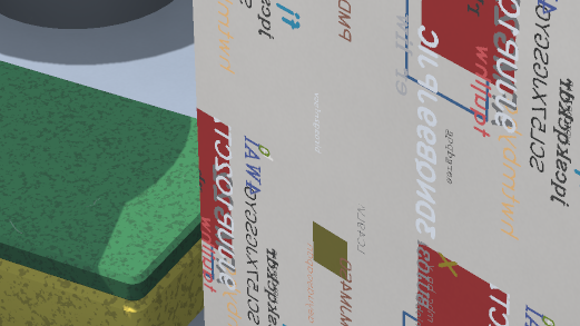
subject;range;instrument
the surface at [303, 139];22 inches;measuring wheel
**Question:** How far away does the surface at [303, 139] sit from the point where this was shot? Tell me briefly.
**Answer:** The range from the camera to the surface at [303, 139] is 22 inches.

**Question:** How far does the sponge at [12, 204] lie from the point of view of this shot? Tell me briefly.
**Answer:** Relative to the camera, the sponge at [12, 204] sits at a depth of 25.4 inches.

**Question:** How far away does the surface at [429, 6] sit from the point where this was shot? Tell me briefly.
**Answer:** Along the camera's viewing axis, the surface at [429, 6] is 20.3 inches out.

